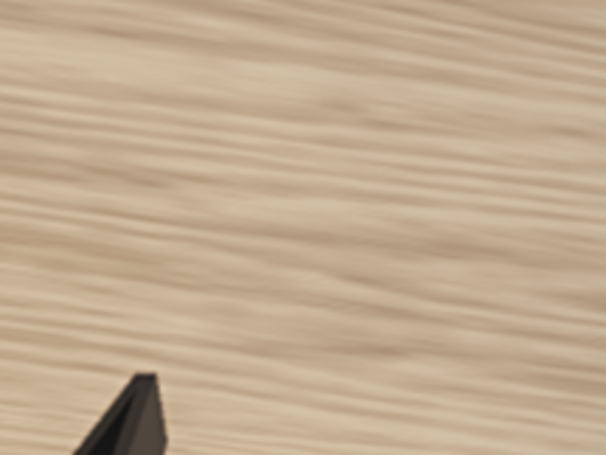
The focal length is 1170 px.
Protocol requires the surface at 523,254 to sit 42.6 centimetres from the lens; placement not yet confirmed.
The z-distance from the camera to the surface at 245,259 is 30 centimetres.
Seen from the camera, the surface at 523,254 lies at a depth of 29.2 centimetres.
